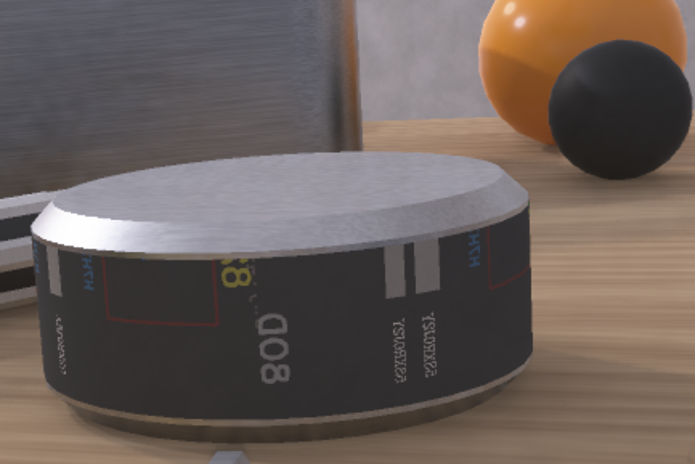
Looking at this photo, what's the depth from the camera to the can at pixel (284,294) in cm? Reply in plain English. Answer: Seen from the camera, the can at pixel (284,294) lies at a depth of 25.2 cm.
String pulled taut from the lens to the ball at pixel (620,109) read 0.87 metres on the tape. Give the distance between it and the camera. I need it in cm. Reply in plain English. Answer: Seen from the camera, the ball at pixel (620,109) lies at a depth of 87 cm.
